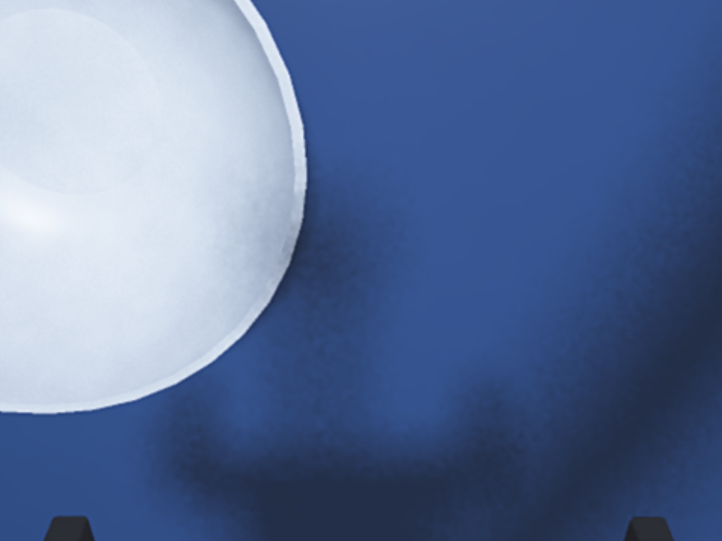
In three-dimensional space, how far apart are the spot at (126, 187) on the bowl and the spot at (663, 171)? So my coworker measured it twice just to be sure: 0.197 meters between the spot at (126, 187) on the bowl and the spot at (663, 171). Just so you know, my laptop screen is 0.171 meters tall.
It comes to 0.197 meters.
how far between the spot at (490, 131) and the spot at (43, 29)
I get 0.152 meters.
